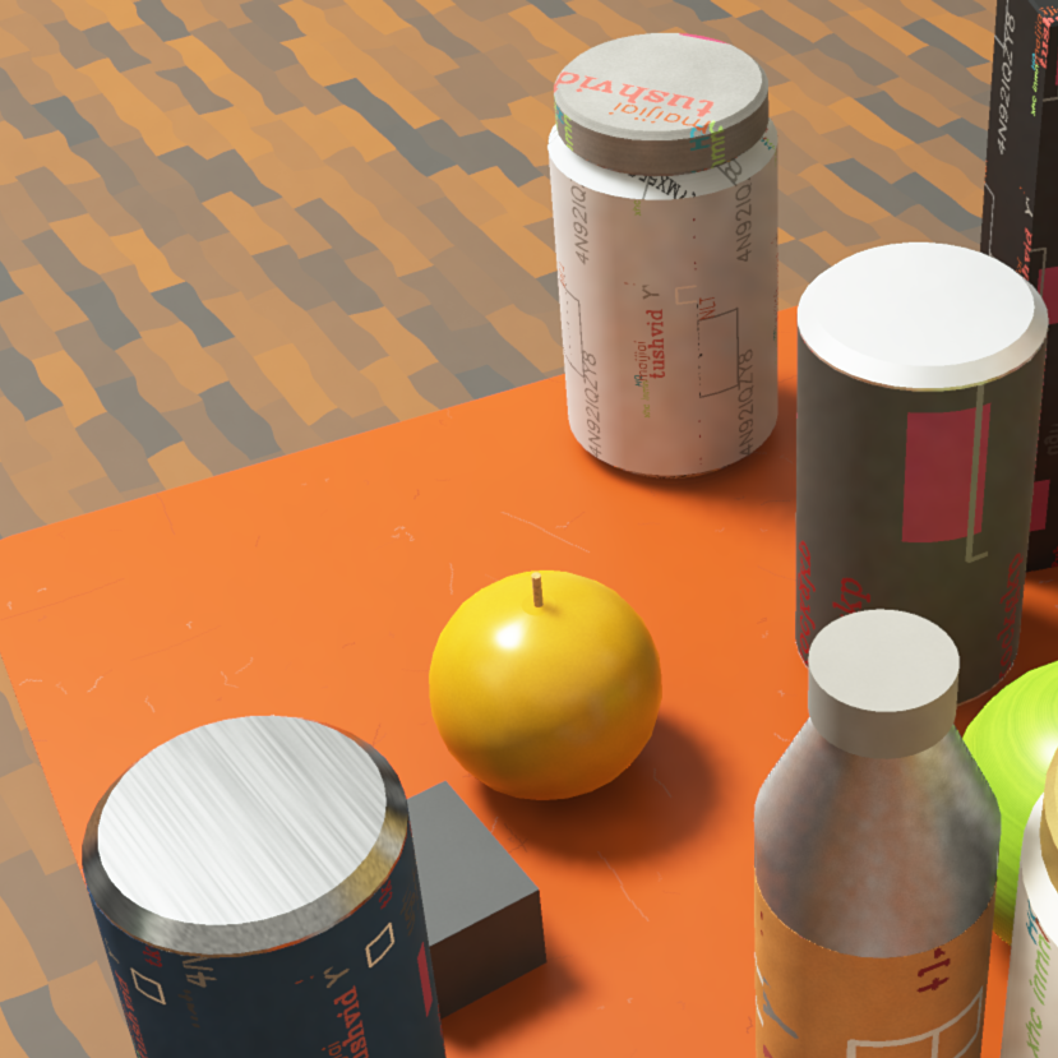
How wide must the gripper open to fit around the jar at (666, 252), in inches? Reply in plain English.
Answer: Maybe 2.7 inches.
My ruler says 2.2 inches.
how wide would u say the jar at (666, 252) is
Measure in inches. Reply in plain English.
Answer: Using the given value, 2.2 inches.
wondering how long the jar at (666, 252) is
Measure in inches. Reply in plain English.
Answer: 4.5 inches end to end.
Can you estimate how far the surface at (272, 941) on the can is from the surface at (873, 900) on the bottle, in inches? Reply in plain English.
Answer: It comes to 3.9 inches.
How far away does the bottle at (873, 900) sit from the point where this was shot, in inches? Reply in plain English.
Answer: The depth is 14.9 inches.
